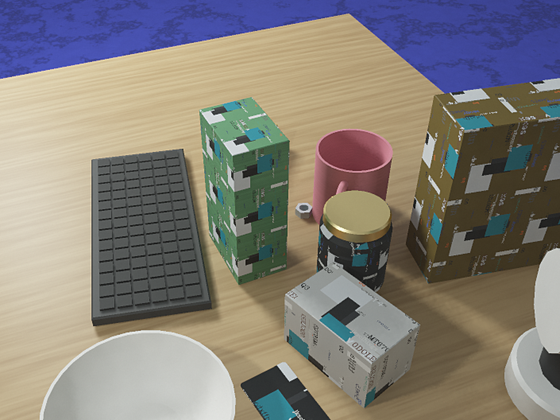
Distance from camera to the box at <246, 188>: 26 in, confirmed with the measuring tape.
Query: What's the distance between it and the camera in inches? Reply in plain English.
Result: According to the information above, 26 in.
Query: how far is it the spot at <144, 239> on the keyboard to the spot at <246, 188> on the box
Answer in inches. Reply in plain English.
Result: I get 7.3 in.
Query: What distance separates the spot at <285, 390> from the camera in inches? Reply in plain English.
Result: The depth is 25 in.
